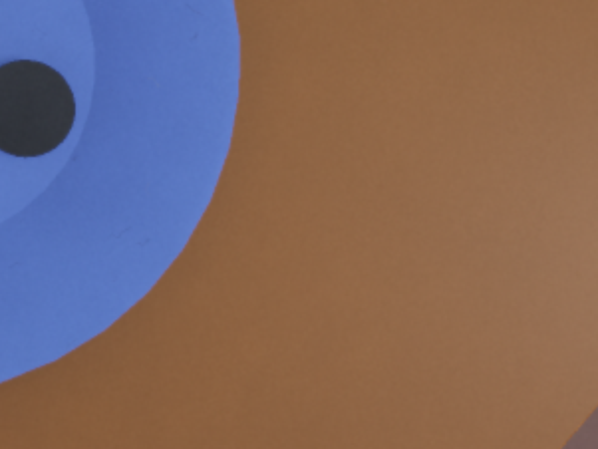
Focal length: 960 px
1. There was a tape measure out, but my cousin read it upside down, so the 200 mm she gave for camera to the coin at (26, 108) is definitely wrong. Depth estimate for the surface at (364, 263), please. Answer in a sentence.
The depth of the surface at (364, 263) is 274 mm.
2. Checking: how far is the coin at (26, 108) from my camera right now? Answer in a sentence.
Seen from the camera, the coin at (26, 108) lies at a depth of 237 mm.
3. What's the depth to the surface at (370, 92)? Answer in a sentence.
The depth of the surface at (370, 92) is 269 mm.
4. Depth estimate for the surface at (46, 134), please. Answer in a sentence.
The surface at (46, 134) sits 239 mm from the camera.
